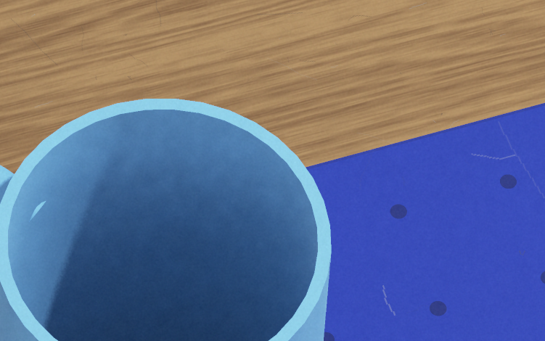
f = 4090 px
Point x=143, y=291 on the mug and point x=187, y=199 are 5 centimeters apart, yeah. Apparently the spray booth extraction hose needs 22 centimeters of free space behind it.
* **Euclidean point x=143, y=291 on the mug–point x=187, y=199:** 5 centimeters
